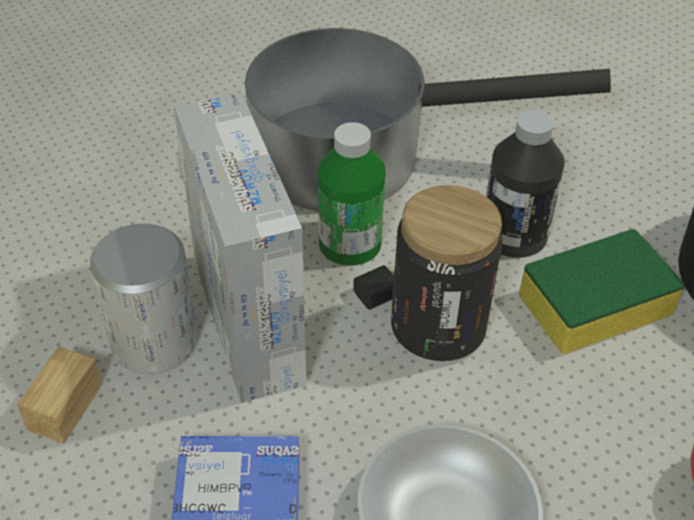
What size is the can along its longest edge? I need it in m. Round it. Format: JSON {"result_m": 0.12}
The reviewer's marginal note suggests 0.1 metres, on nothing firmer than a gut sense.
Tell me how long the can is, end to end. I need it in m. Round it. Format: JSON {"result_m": 0.12}
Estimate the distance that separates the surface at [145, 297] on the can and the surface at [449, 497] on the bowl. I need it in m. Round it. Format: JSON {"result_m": 0.27}
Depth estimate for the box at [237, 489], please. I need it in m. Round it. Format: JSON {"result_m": 0.73}
